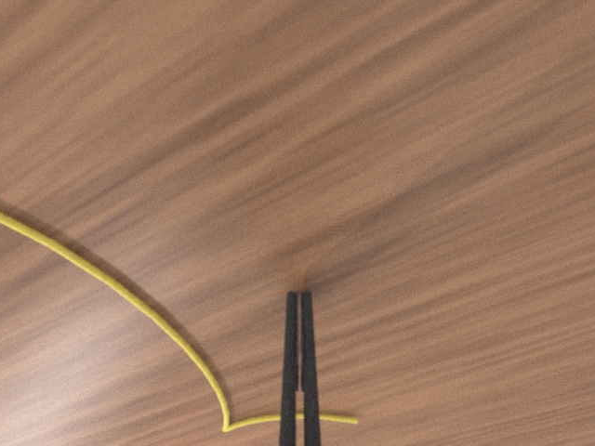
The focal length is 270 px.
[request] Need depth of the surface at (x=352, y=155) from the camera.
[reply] It's roughly 0.102 m from the lens.
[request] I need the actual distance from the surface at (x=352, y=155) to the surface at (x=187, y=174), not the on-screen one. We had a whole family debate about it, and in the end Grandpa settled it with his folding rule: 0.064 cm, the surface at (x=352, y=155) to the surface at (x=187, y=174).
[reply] I think there's been a mix-up: it looks like 0.064 m, not 0.064 cm.
